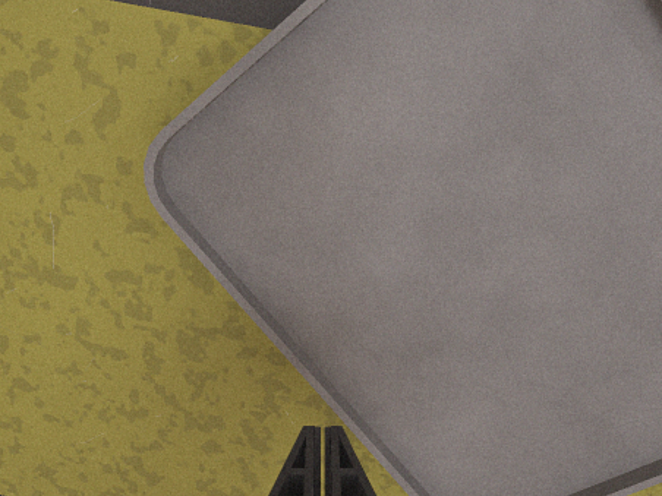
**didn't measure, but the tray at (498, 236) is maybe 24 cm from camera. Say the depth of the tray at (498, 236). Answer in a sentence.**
Measured from the camera, the tray at (498, 236) is 22.6 cm away.

